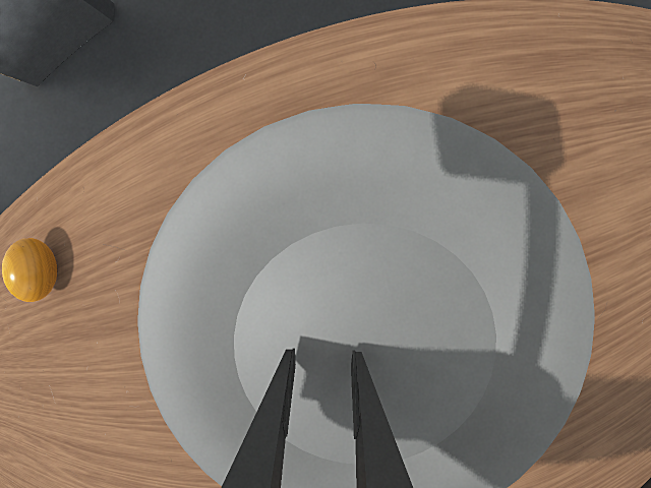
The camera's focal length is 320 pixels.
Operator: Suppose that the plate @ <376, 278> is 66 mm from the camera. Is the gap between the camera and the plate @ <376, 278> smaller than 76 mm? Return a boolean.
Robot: True
